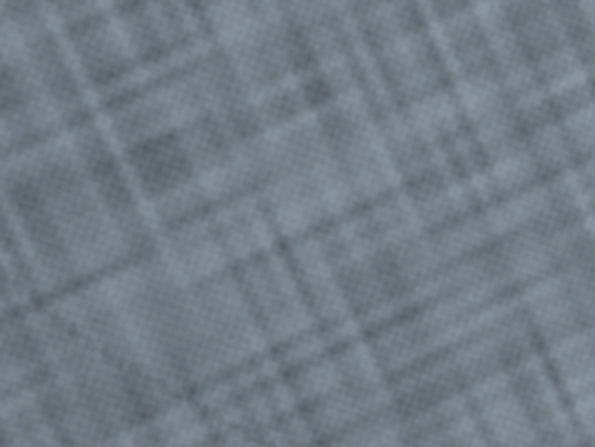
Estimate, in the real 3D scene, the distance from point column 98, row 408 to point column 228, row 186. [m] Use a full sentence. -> The direct distance between point column 98, row 408 and point column 228, row 186 works out to 0.02 meters.
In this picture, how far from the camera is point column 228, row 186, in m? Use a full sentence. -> The range from the camera to point column 228, row 186 is 0.127 meters.
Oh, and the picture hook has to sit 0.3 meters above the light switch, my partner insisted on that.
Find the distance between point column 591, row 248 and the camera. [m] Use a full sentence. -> The camera is separated from point column 591, row 248 by 0.13 meters.
